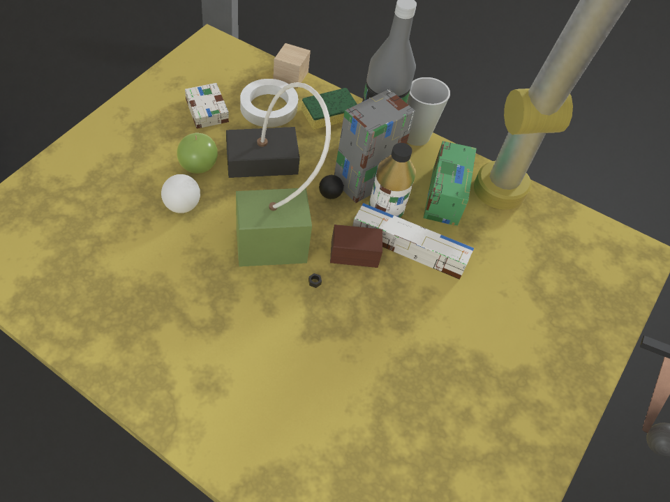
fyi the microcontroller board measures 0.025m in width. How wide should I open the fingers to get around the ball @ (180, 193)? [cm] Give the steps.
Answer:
Distance from the camera ≈ 111.8 cm
Opposite edges: (161, 193), (199, 193)
Size in the image = 199 − 161 = 38 px
Focal length ≈ 660 px
Physical size = distance from the camera × size in the image / focal length = 111.8 × 38 / 660 = 6.4 cm
